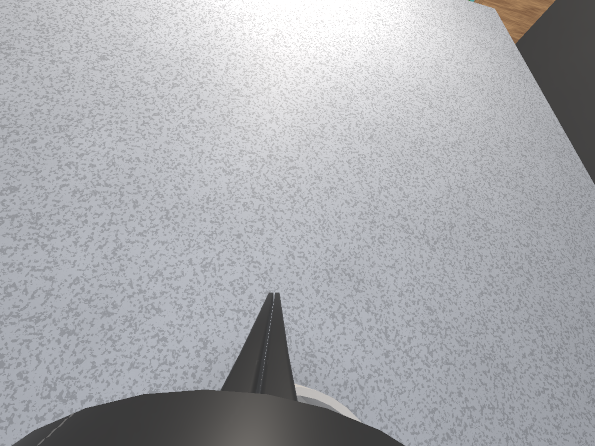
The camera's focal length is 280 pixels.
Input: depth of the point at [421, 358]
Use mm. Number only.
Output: 211
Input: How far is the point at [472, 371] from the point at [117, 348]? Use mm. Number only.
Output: 253
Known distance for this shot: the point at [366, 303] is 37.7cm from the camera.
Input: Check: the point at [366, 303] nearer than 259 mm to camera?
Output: No
